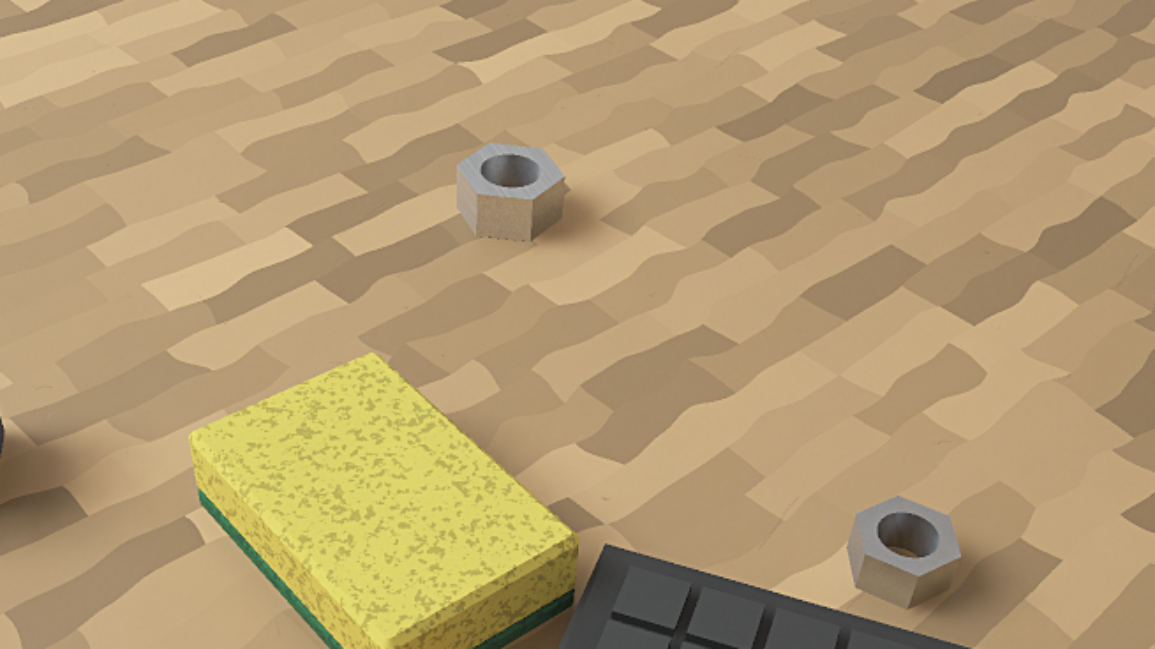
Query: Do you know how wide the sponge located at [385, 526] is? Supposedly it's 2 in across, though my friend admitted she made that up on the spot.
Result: 2.5 in
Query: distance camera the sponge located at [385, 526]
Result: 13.8 in
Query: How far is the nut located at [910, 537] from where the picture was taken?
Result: 15.4 in
